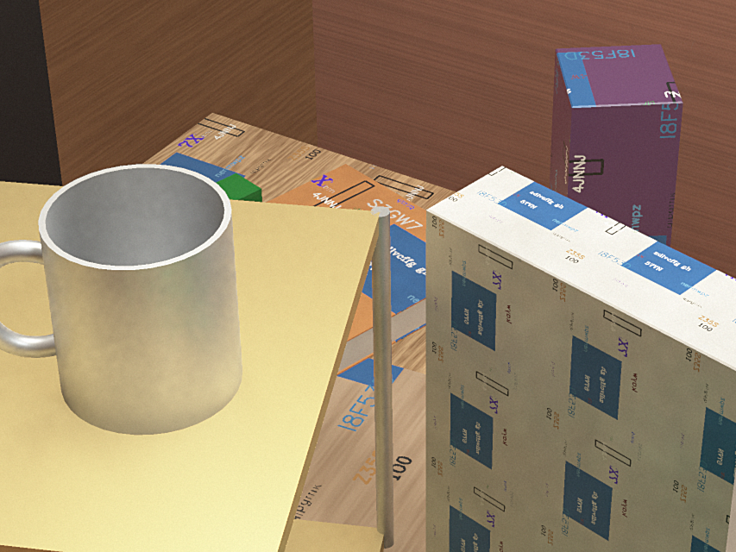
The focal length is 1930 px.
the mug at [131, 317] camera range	823mm
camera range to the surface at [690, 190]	1537mm
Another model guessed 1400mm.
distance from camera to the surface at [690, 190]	1537mm
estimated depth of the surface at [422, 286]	1311mm
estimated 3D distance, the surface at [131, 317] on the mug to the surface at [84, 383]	50mm
